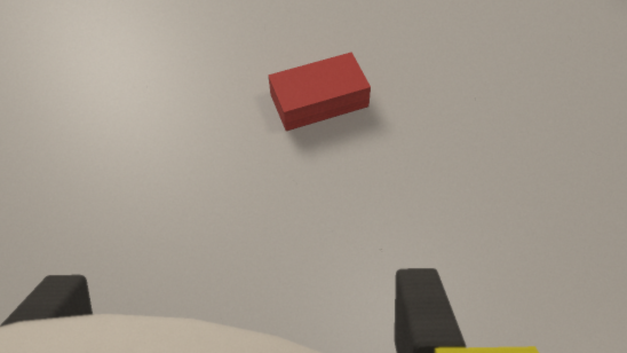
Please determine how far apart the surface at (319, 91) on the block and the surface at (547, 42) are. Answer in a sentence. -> The straight-line distance between the surface at (319, 91) on the block and the surface at (547, 42) is 140 mm.
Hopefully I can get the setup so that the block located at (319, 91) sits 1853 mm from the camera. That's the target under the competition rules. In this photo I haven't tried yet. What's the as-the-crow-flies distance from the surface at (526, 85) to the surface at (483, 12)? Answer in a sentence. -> The straight-line distance between the surface at (526, 85) and the surface at (483, 12) is 59 mm.
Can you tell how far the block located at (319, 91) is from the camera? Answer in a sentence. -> Relative to the camera, the block located at (319, 91) sits at a depth of 290 mm.
